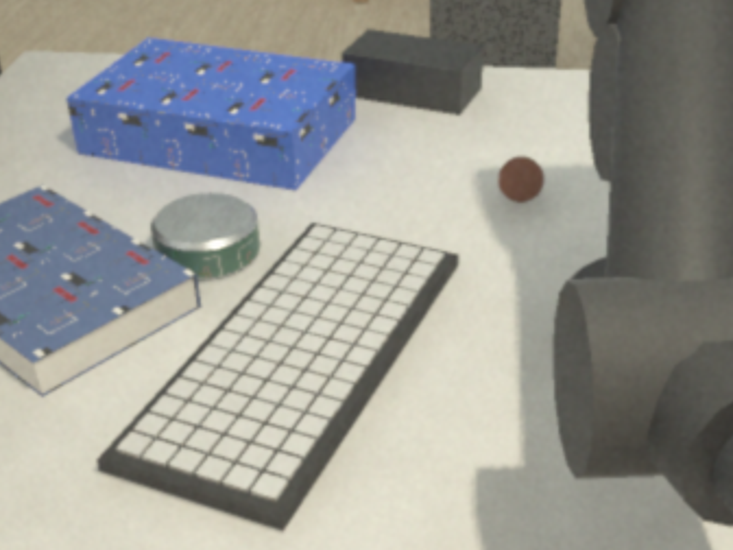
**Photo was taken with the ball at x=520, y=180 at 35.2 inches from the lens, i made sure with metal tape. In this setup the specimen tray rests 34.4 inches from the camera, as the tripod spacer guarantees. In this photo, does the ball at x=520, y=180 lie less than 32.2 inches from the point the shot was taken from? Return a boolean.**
False

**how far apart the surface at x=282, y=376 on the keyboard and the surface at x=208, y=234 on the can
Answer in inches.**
It comes to 6.6 inches.

